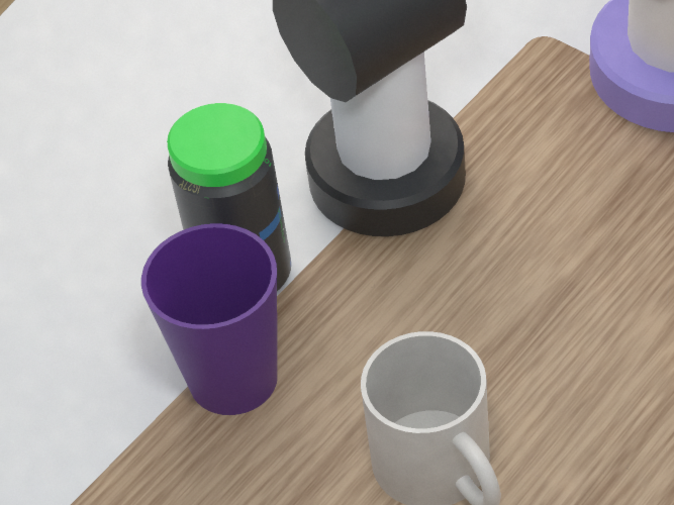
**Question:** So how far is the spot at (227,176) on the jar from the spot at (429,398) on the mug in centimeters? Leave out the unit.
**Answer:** 18

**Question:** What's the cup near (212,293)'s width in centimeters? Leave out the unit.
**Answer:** 7.1

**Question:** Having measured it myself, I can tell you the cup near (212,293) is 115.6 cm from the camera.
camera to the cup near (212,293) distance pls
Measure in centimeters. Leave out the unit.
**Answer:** 115.6

